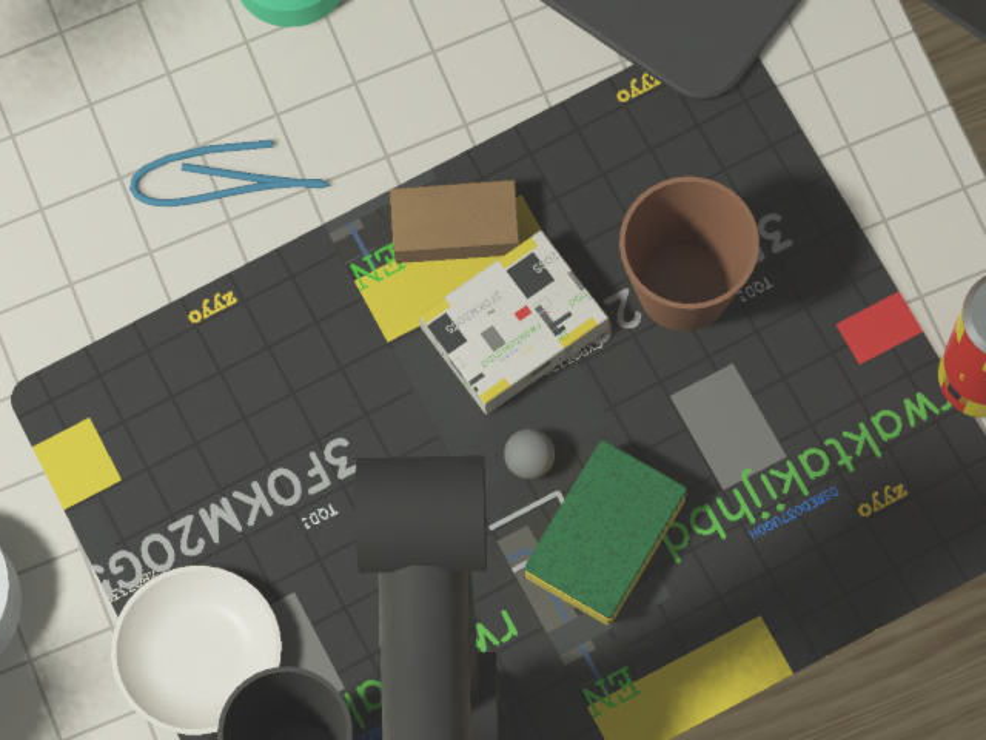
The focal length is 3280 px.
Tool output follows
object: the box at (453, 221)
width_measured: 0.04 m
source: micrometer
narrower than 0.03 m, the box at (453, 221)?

no

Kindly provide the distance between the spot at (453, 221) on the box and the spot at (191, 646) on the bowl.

0.27 m

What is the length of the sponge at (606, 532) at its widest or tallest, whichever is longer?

0.09 m

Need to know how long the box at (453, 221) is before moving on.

0.07 m

